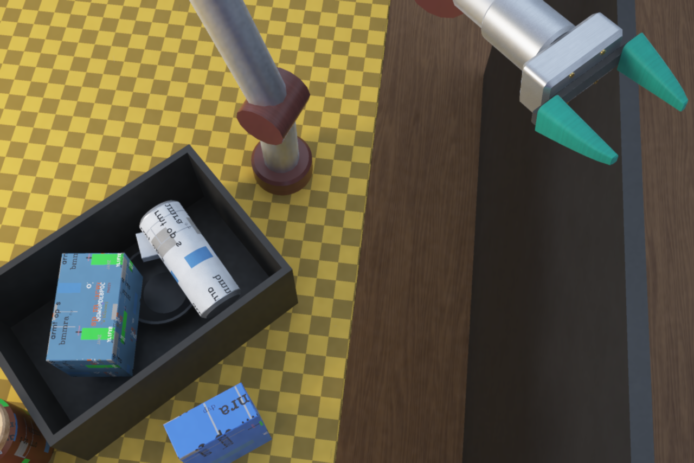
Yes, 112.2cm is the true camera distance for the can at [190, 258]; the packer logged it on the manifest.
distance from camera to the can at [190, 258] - 112.2cm
